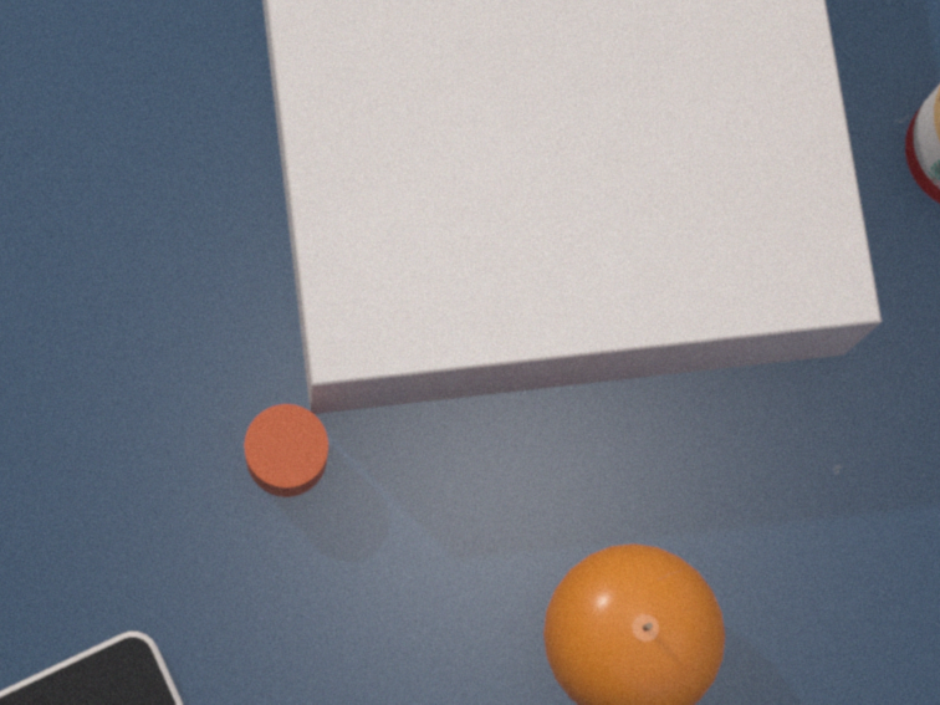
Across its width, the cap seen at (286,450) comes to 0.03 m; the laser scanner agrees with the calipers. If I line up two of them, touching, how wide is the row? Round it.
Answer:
0.06 m
